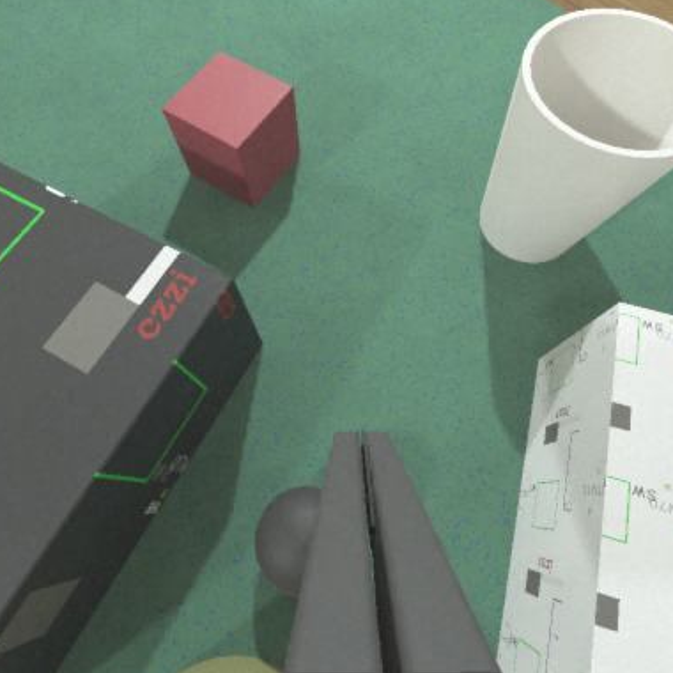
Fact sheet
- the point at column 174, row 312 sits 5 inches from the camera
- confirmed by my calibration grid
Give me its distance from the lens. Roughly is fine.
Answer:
5 inches
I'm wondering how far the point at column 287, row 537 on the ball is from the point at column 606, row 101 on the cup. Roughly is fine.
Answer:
roughly 8 inches
